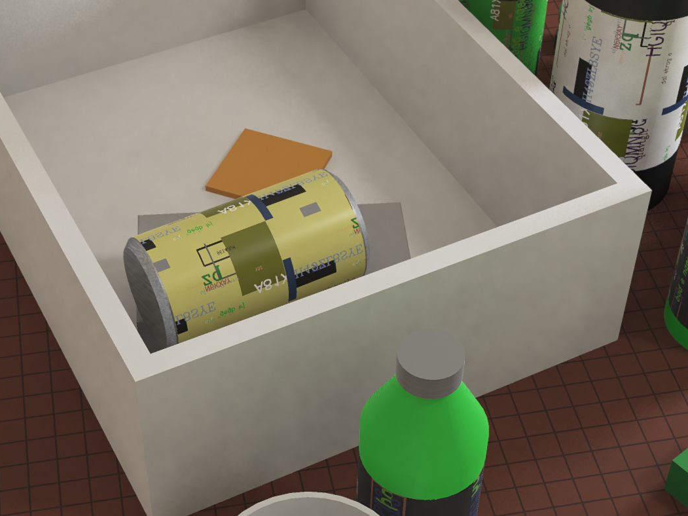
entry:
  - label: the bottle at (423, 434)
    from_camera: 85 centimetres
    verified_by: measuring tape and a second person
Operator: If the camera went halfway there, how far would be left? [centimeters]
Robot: 42.5
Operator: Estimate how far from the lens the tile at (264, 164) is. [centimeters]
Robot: 128.1
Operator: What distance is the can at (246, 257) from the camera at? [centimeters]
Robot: 100
